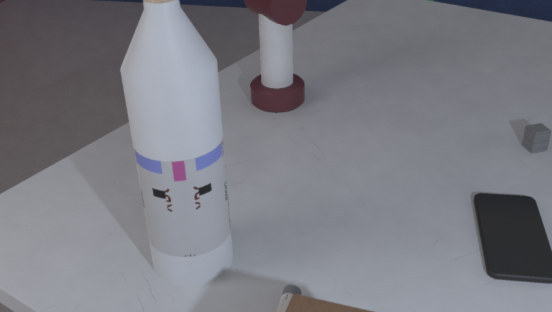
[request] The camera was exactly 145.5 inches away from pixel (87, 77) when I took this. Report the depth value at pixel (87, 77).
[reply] 145.5 inches.
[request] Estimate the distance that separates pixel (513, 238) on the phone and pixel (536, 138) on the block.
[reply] 10.8 inches.
